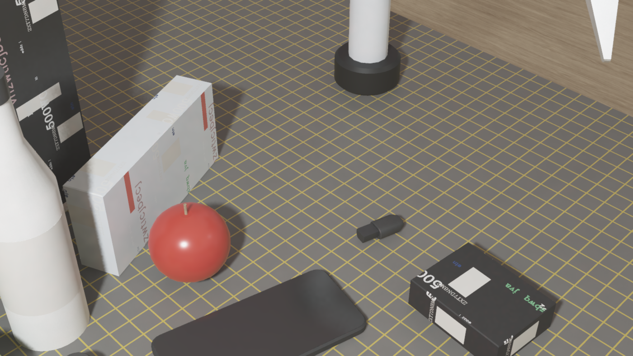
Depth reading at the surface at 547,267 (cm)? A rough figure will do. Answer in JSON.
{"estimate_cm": 72}
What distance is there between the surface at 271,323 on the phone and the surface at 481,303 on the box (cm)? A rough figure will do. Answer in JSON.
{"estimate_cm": 16}
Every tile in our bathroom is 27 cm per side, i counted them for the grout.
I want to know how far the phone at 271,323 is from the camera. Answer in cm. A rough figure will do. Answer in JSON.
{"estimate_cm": 66}
